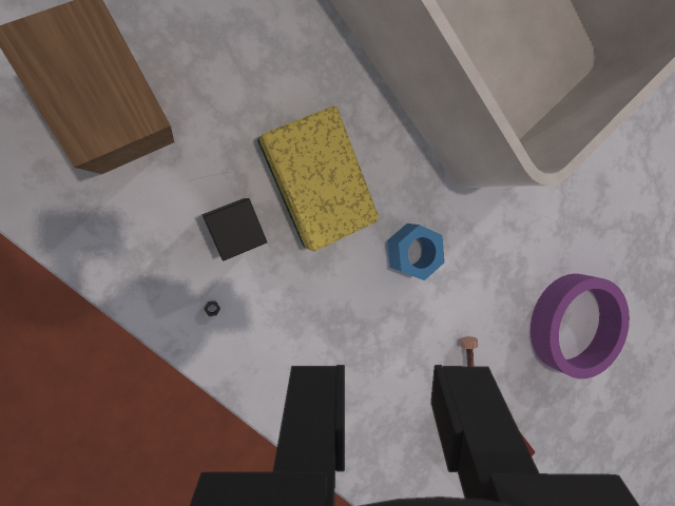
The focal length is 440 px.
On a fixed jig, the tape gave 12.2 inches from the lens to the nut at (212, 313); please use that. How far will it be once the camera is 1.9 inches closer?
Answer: 10.3 inches
